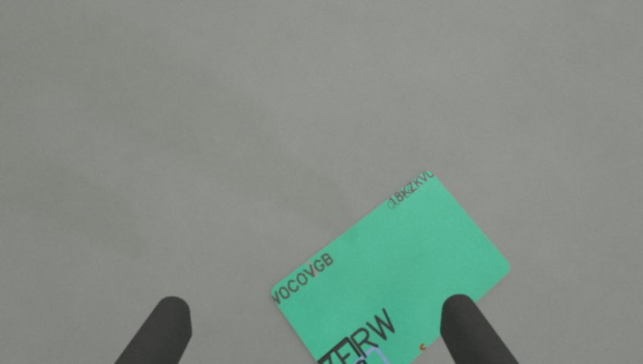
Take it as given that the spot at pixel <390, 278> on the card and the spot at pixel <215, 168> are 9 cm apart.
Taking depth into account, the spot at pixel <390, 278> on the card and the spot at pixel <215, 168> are 9 cm apart.
